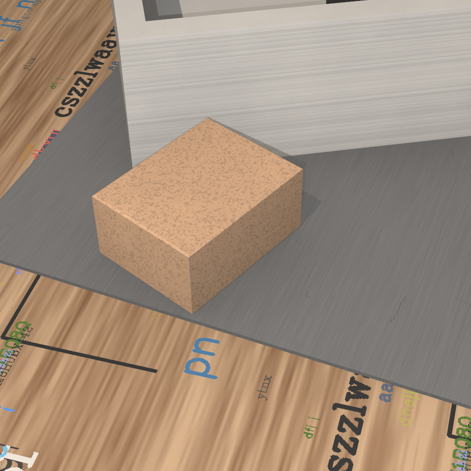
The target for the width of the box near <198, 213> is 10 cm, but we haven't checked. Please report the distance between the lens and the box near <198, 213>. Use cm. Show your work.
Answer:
True size ≈ 8.1 cm
Edge pixels: (125, 268), (268, 151)
Size in pixels = sqrt((268 - 125)^2 + (268 - 151)^2) = 185 px
Focal length ≈ 1020 px
Depth = focal length * true size / size in pixels = 1020 * 8.1 / 185 = 44.7 cm
